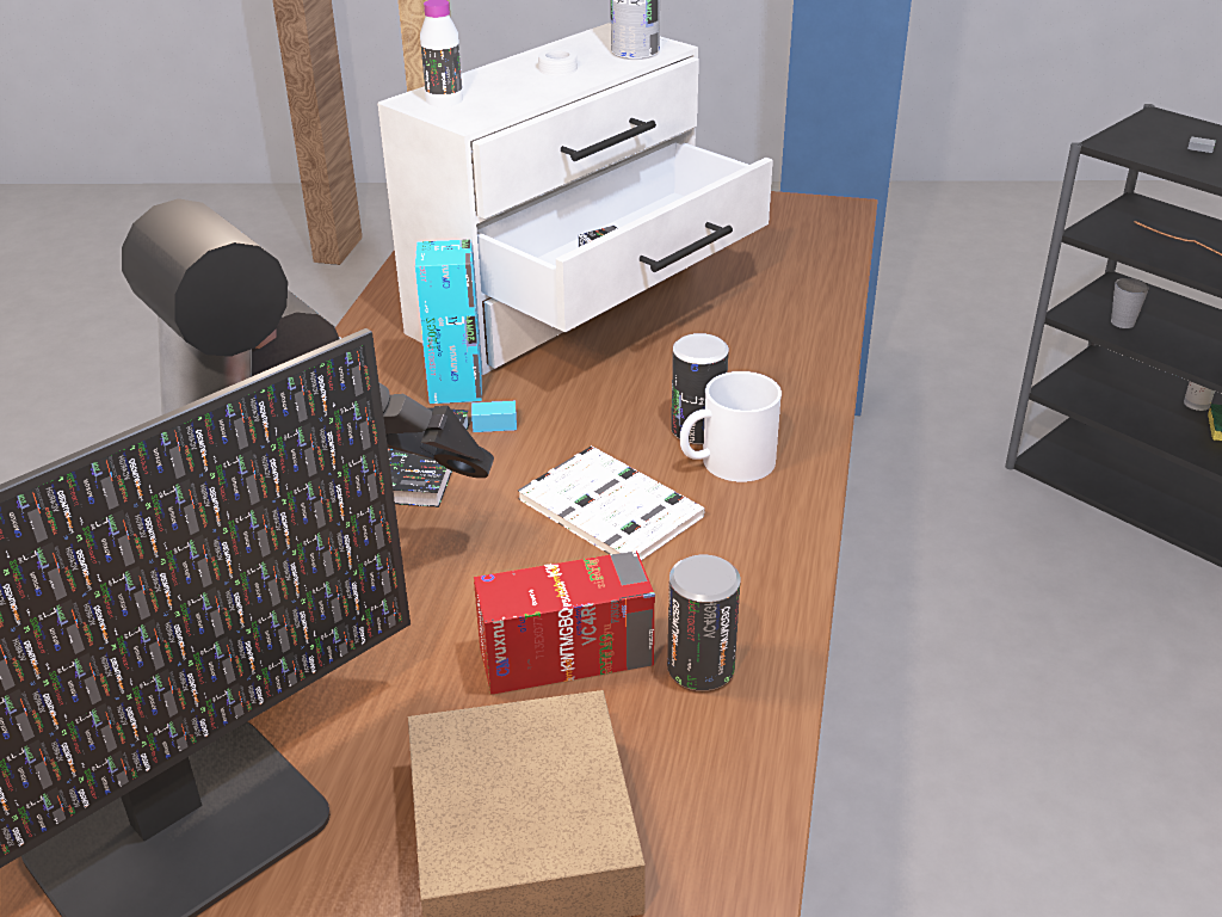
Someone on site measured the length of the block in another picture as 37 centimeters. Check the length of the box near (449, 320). 20.5 centimeters.
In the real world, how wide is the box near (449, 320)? 6.7 centimeters.
